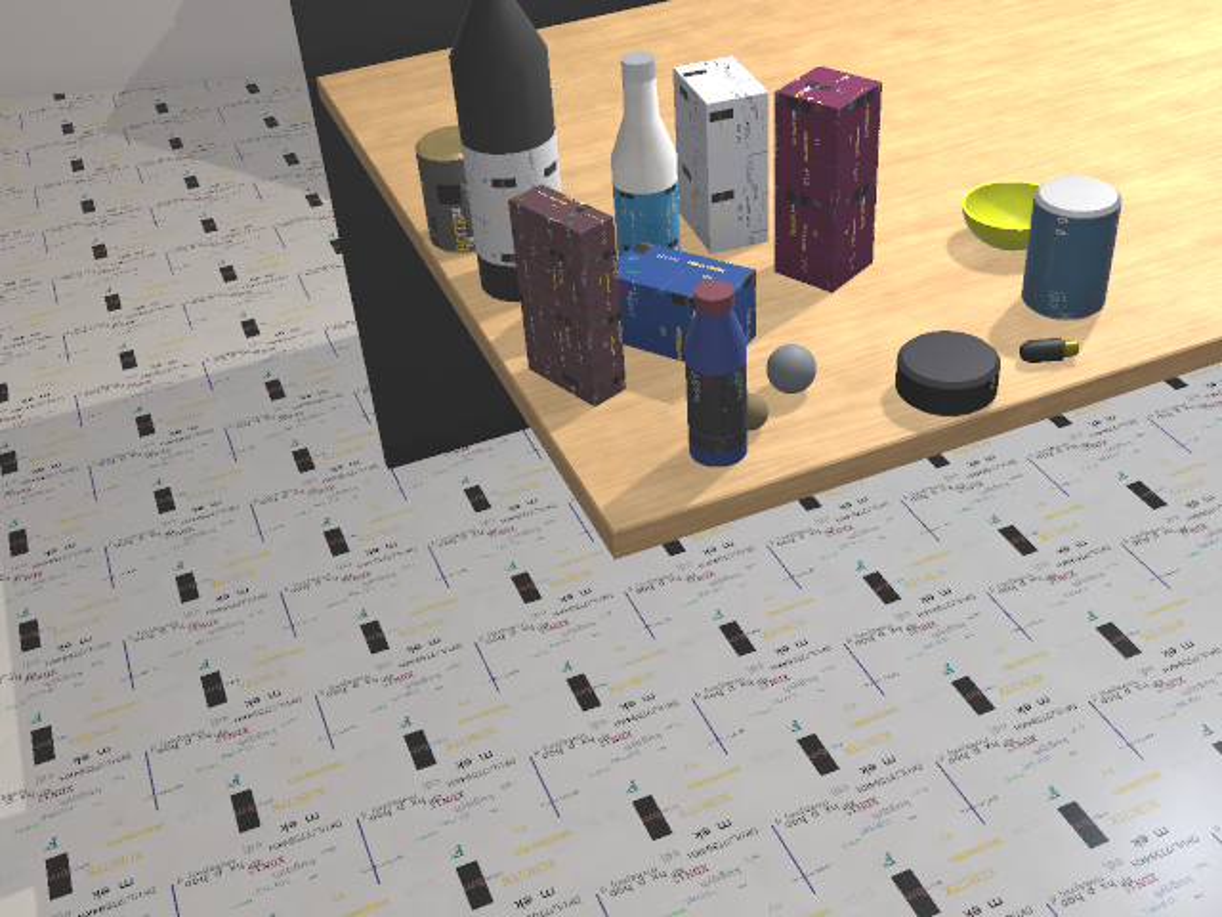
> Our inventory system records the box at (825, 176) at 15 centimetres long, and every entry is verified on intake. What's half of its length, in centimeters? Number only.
7.5
